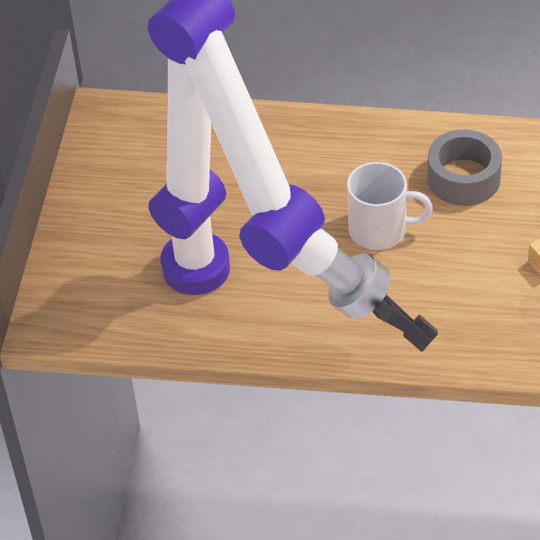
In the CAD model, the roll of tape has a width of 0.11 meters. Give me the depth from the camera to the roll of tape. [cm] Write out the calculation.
Actual size = 11.0 cm (given)
Edges: (427, 167), (501, 167)
Size in pixels = 501 − 427 = 74 px
Focal length ≈ 1890 px
Depth = focal length × actual size / size in pixels = 1890 × 11.0 / 74 = 280.9 cm
